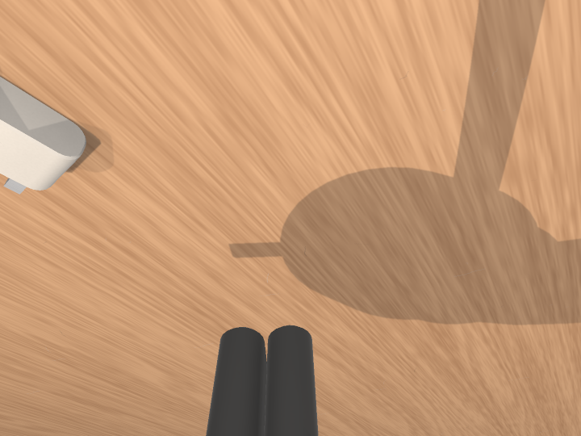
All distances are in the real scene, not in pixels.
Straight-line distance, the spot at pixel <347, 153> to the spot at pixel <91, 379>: 30.2 centimetres.
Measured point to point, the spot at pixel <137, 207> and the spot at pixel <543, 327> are 26.8 centimetres apart.
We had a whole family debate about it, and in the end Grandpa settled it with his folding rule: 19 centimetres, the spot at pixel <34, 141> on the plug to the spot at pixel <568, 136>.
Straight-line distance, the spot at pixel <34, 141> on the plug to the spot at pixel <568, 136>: 19 centimetres.
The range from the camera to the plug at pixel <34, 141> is 14.4 centimetres.
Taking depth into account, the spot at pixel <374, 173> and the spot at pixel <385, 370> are 21.4 centimetres apart.
